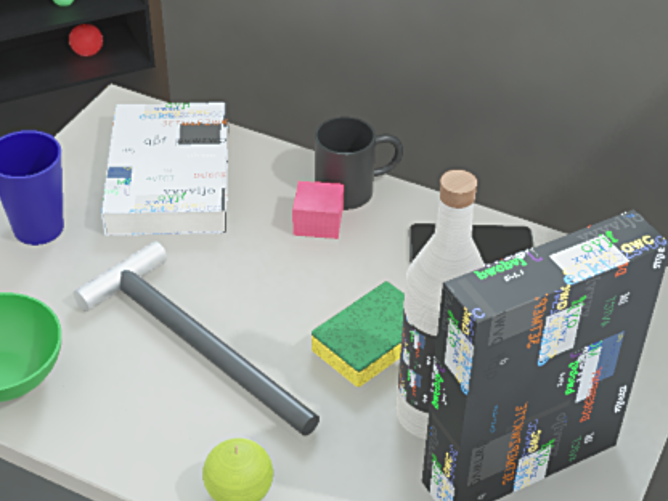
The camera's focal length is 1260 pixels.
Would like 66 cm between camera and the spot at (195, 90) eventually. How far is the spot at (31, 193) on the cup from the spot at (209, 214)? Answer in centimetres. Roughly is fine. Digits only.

20

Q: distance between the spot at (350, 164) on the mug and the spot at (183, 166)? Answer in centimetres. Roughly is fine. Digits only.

20

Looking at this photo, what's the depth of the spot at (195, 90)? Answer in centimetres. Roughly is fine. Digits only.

181

